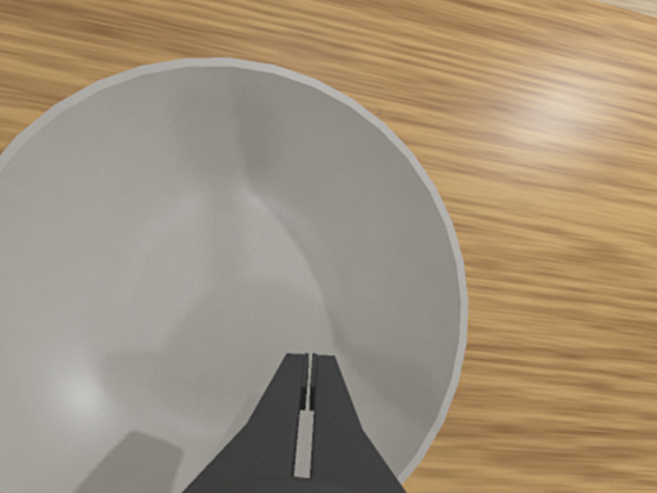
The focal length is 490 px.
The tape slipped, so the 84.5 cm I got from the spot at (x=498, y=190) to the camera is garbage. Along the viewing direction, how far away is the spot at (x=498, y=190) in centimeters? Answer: 23.4
